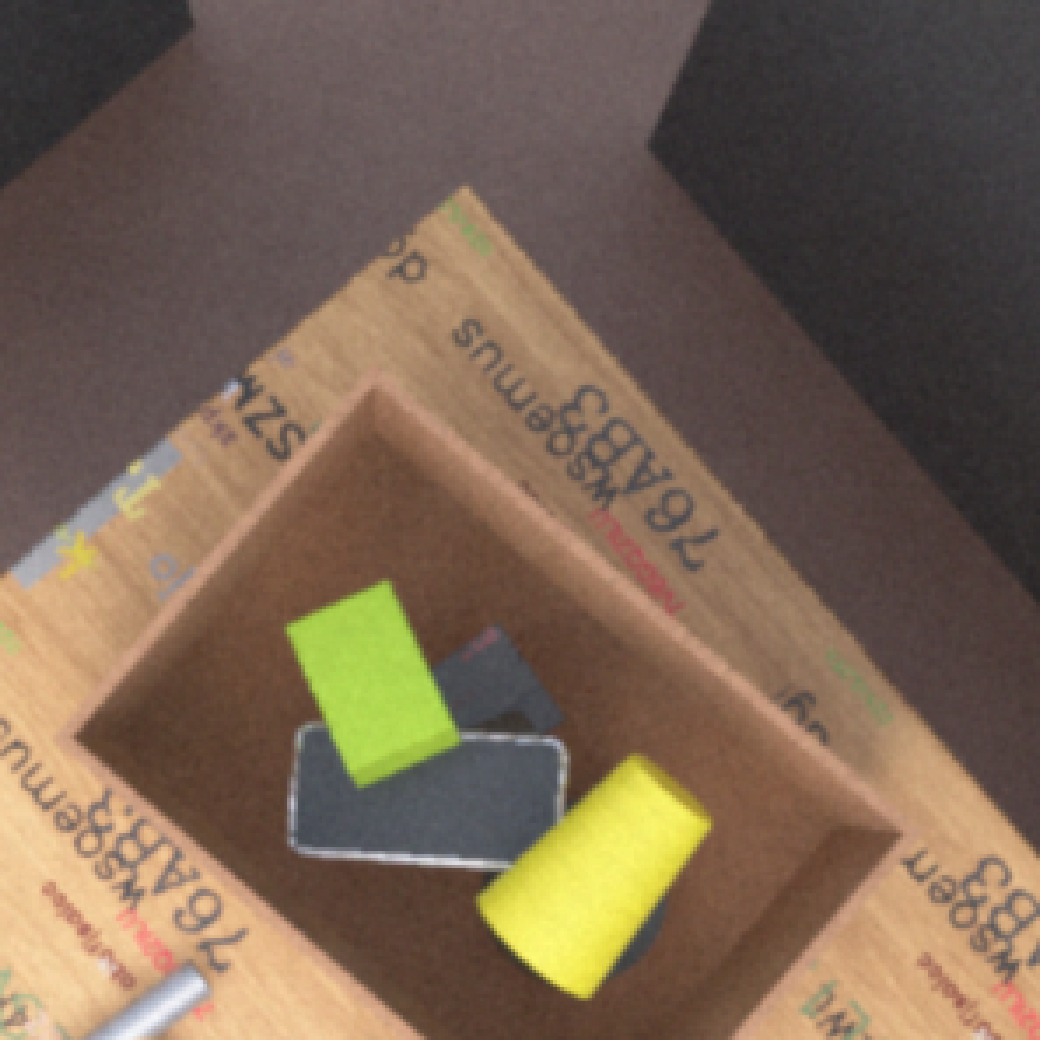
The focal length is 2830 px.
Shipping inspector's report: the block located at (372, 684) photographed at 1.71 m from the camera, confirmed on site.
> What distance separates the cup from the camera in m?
That's 1.66 m.
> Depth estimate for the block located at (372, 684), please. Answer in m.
1.71 m from the camera.
